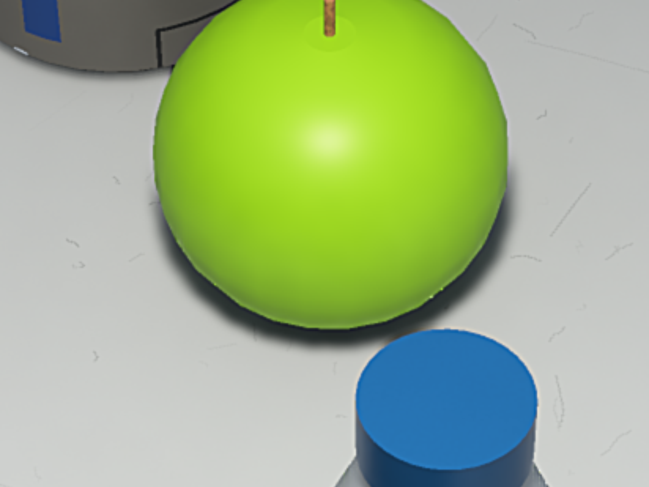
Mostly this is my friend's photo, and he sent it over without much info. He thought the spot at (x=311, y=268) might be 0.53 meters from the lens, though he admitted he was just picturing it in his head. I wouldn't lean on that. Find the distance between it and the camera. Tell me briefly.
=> The spot at (x=311, y=268) is at a depth of 0.65 meters.
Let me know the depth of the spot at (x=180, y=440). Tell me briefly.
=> The distance from the camera to the spot at (x=180, y=440) is 0.67 meters.
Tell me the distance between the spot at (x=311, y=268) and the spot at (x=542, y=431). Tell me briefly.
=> Straight-line distance, the spot at (x=311, y=268) to the spot at (x=542, y=431): 0.07 meters.
